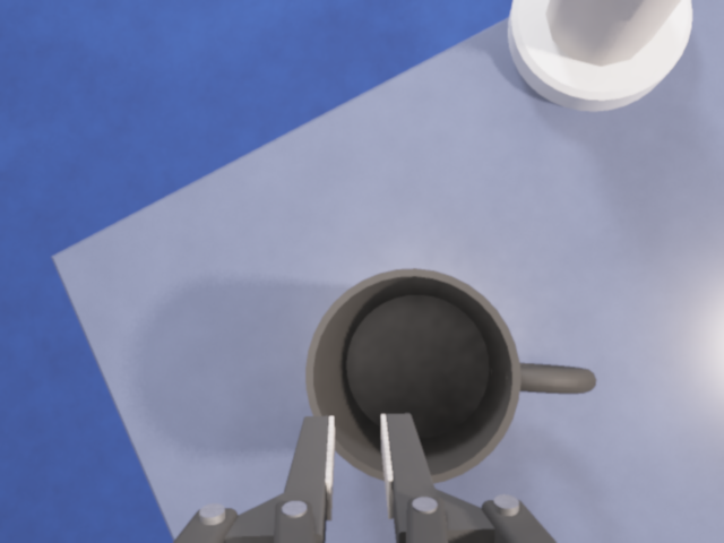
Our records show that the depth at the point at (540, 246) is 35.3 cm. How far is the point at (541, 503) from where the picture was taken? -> 33.9 cm from the camera.
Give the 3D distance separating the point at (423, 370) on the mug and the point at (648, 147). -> Straight line: 16.6 cm.
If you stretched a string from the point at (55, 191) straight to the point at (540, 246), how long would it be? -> It comes to 127.5 cm.
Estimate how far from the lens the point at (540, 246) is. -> 35.3 cm, going by the figure you gave.
